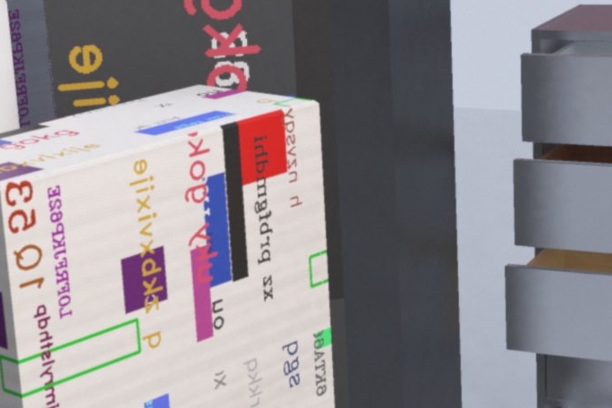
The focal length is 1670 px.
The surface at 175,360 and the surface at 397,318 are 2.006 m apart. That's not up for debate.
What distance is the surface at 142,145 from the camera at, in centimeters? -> 38.1 cm.
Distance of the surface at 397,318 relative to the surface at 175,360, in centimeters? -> 200.6 cm.
